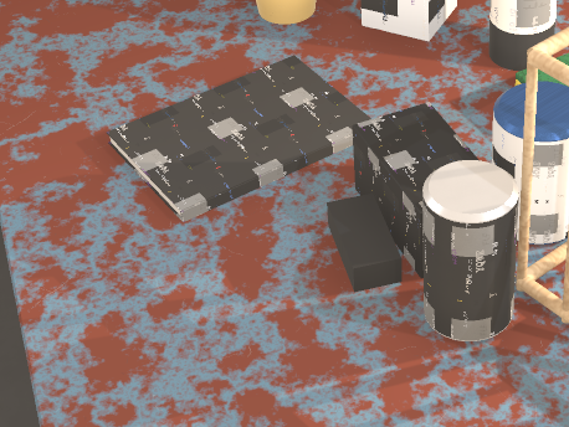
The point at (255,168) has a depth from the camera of 1.142 m.
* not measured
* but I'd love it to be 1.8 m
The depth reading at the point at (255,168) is 1.142 m.
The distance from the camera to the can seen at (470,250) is 0.927 m.
